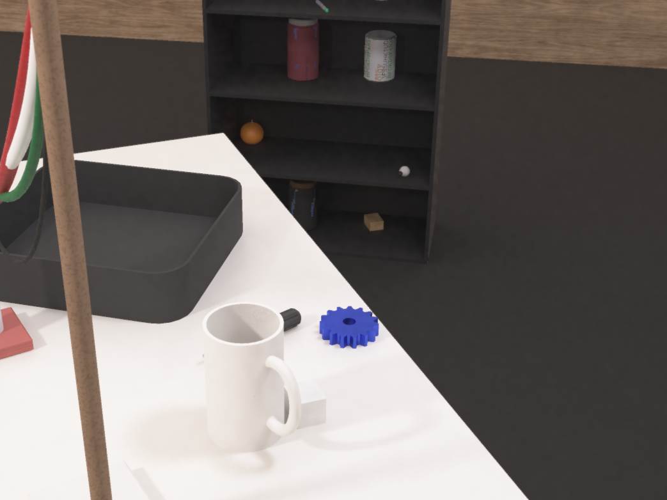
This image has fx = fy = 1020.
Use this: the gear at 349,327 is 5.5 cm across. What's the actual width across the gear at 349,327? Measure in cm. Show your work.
Physical span = 5.5 cm (as stated)
So the width is 5.5 cm.
